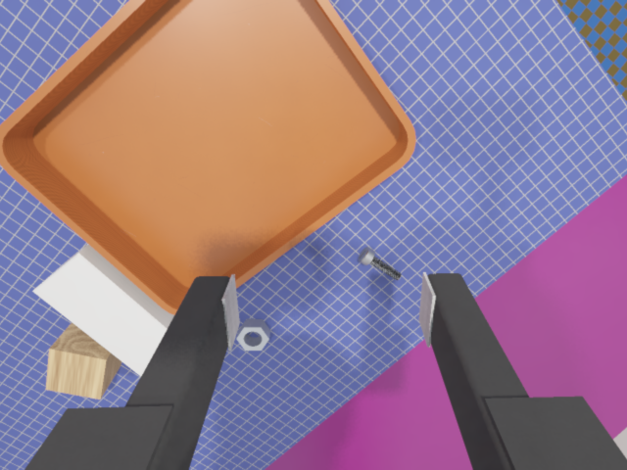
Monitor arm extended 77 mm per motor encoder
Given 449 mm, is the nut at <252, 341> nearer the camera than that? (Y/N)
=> Y
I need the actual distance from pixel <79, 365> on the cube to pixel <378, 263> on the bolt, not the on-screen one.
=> Approximately 197 mm
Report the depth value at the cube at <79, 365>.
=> Approximately 287 mm
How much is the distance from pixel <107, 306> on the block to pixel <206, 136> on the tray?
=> Approximately 114 mm
